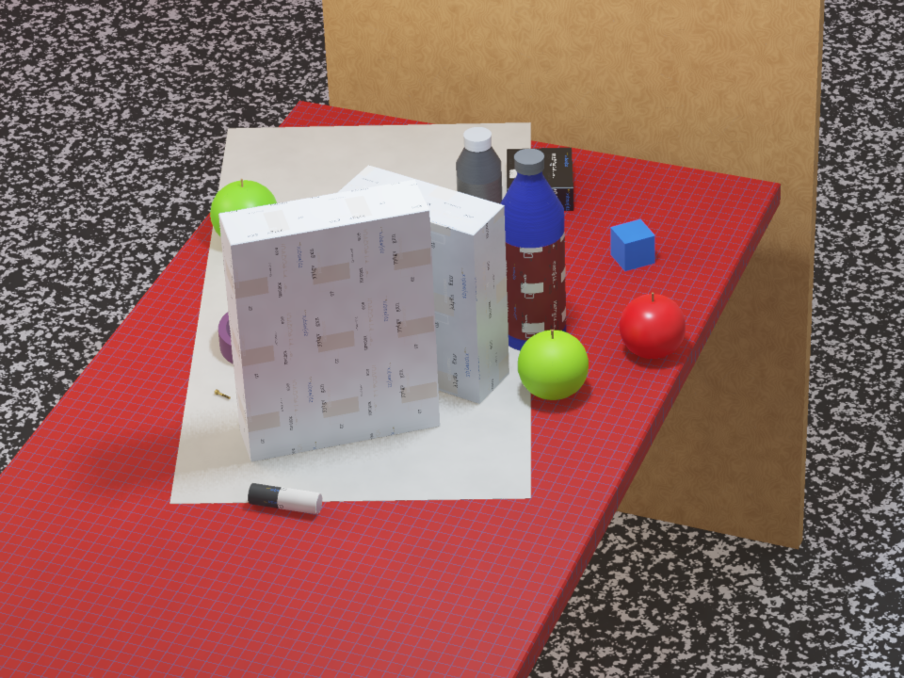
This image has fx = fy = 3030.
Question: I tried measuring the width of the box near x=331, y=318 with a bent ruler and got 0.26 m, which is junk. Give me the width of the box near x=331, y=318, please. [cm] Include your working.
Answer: Distance from the camera ≈ 294.4 cm
Opposite edges: (230, 330), (434, 310)
Size in pixels = √((434 − 230)² + (330 − 310)²) = 205 px
Real size = distance from the camera × size in pixels / focal length = 294.4 × 205 / 3030 = 19.9 cm
